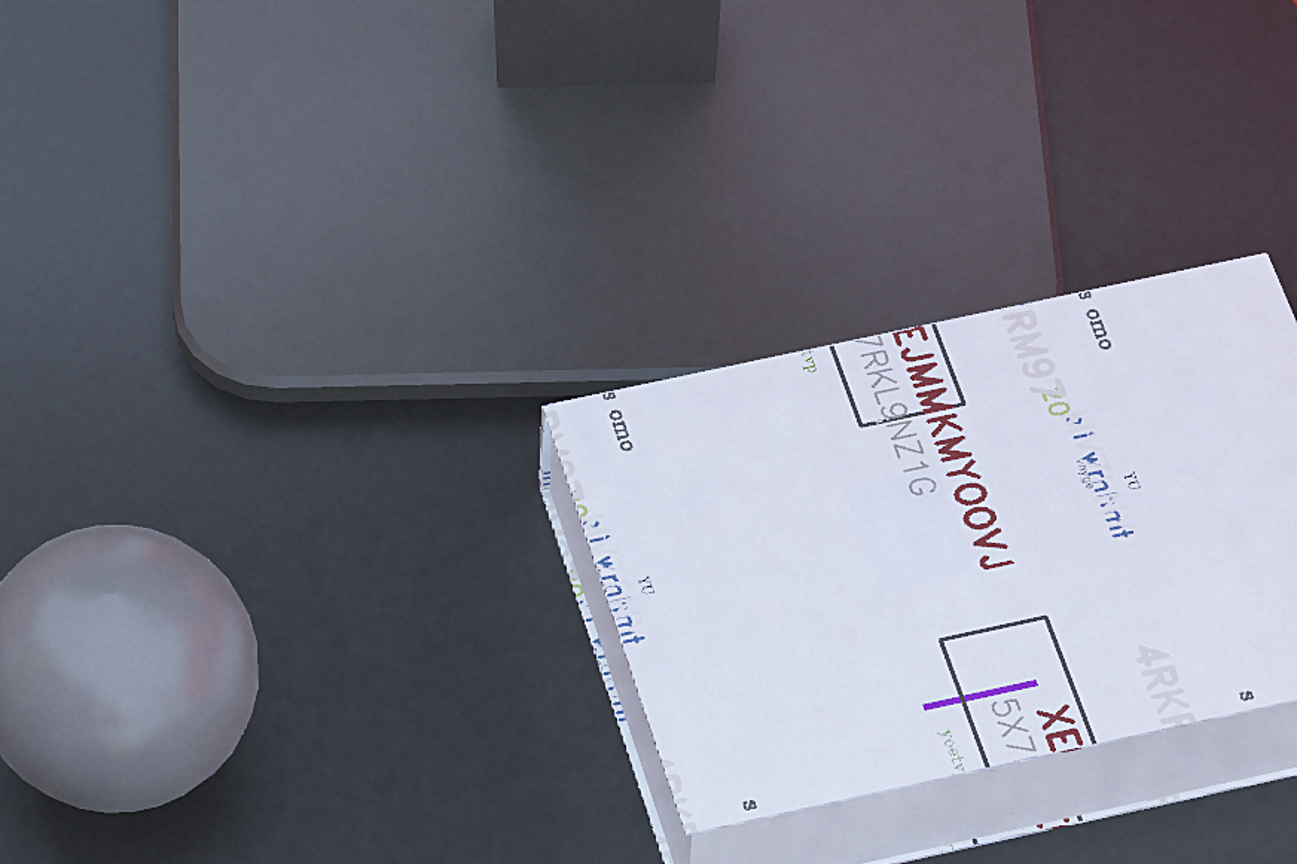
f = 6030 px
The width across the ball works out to 0.07 meters.
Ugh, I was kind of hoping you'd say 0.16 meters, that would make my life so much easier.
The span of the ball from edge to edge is 0.07 meters.
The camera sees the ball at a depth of 1.37 meters.
